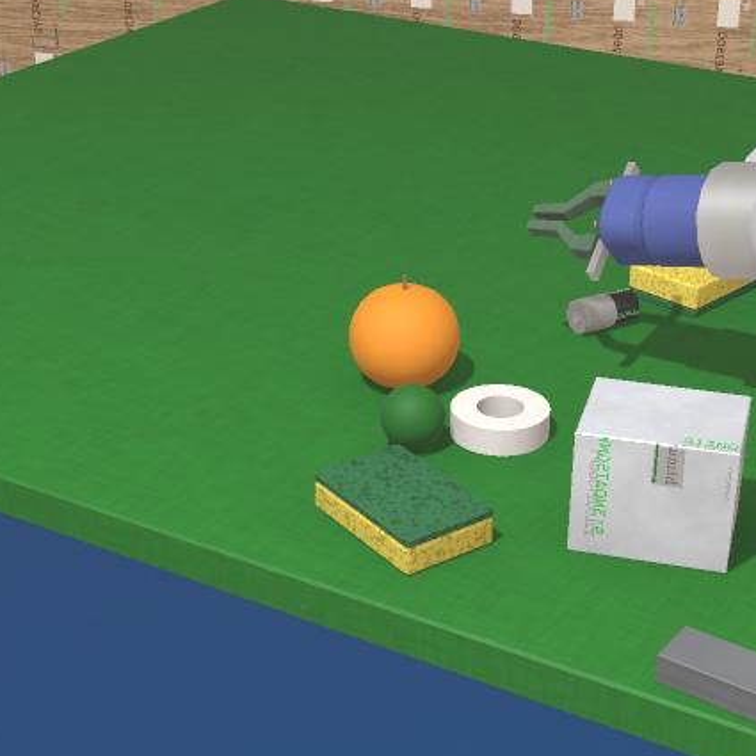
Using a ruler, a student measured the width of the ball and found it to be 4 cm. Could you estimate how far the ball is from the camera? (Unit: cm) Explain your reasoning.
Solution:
Actual size = 4.0 cm (your figure)
Edge pixels: (381, 417), (443, 417)
Size in pixels = 443 - 381 = 62 px
Focal length ≈ 1630 px
Distance = focal length · actual size / size in pixels = 1630 · 4.0 / 62 = 105.2 cm
